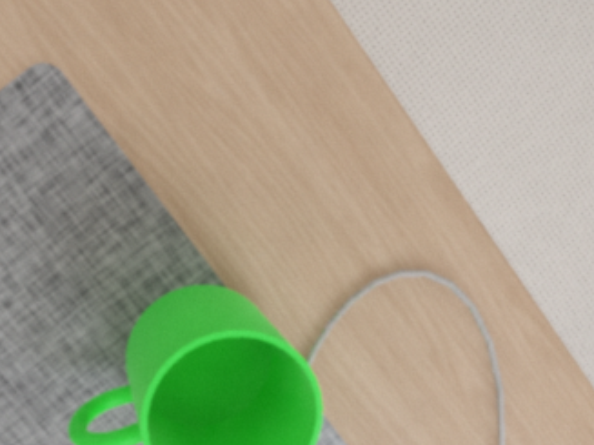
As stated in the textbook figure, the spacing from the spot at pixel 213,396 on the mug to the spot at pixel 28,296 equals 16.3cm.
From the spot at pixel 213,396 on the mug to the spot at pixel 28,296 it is 16.3cm.
